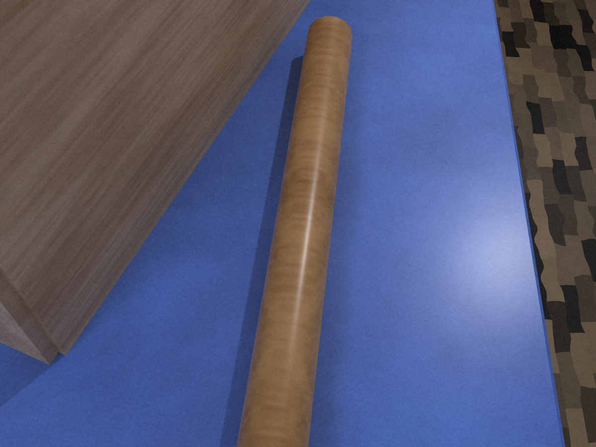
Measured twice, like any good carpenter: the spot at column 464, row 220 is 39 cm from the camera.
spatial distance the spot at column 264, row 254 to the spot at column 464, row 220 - 12.4 cm
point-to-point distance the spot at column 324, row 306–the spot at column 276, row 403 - 7.9 cm
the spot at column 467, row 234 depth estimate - 38.4 cm
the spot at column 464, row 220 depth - 39 cm
